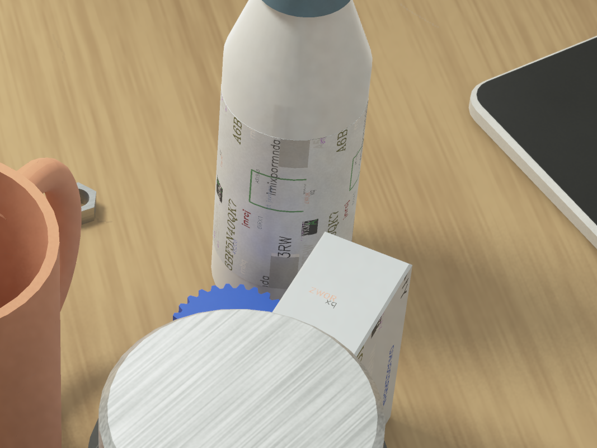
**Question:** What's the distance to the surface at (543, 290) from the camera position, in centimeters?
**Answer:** 79.5

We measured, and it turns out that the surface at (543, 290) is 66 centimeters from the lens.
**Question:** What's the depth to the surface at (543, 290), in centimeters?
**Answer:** 66

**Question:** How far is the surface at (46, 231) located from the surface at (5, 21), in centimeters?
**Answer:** 19.2

